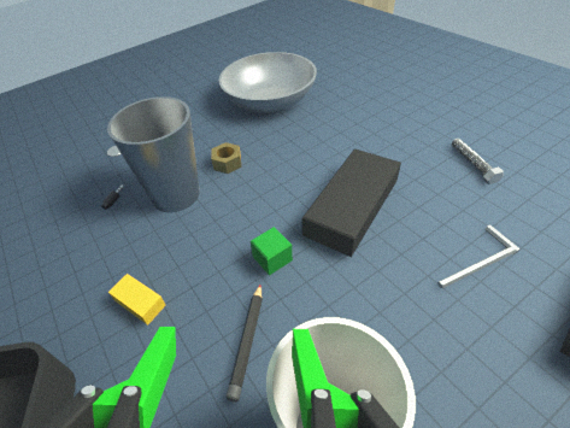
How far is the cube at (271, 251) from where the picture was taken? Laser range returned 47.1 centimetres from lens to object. The cube at (271, 251) has a depth from the camera of 47.1 centimetres.
